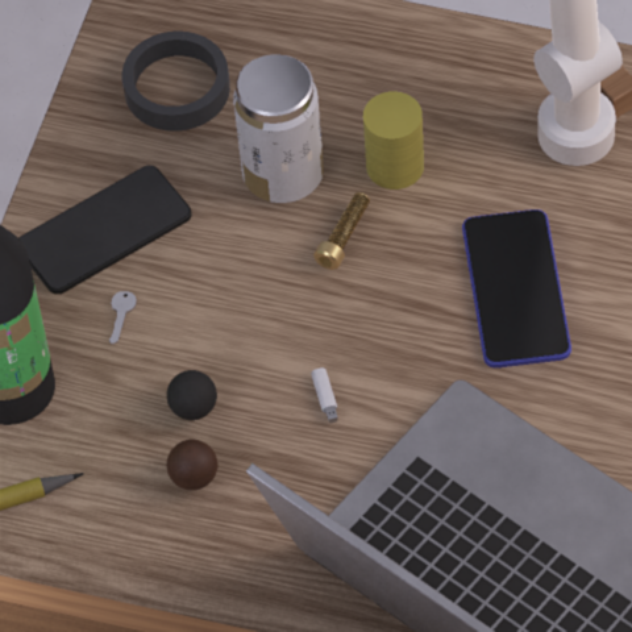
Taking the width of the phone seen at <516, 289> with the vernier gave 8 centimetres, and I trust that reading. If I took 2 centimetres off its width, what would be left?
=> 6 centimetres
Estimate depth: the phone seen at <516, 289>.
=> 305 centimetres
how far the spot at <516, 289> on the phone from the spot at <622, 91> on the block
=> 23 centimetres
